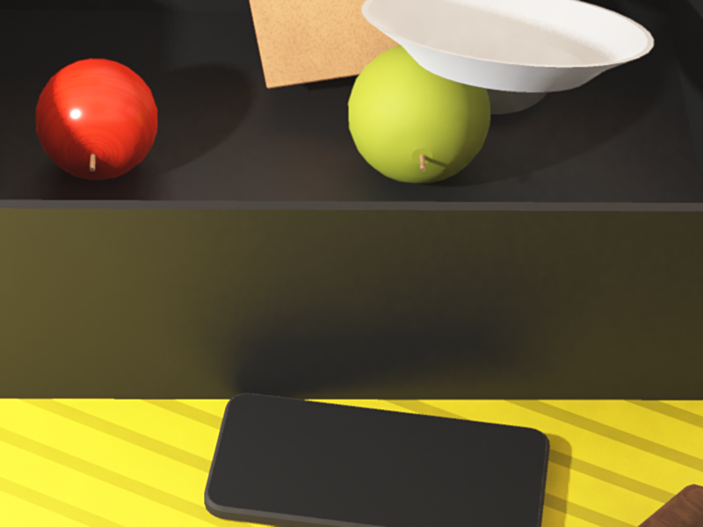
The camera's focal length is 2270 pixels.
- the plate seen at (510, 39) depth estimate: 115 cm.
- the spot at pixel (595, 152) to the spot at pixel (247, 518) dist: 31 cm.
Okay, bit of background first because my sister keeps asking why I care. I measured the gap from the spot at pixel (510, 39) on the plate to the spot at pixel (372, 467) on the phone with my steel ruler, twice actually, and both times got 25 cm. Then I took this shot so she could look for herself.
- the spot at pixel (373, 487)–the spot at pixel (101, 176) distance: 24 cm.
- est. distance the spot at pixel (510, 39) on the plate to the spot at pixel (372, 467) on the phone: 25 cm.
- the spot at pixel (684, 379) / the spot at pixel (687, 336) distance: 3 cm.
